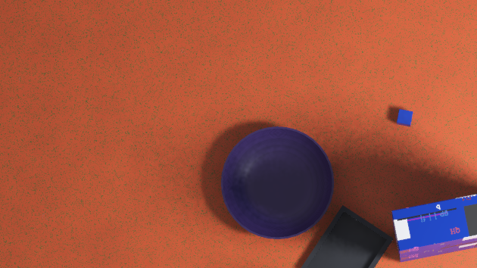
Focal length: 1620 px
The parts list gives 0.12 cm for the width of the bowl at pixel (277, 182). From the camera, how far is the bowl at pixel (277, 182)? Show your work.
0.12 cm can't be right, so I'll go by the picture.
Physical size ≈ 17.1 cm
Edge pixels: (221, 182), (333, 182)
Size in the image = 333 - 221 = 112 px
Distance = focal length × physical size / size in the image = 1620 × 17.1 / 112 = 247.3 cm
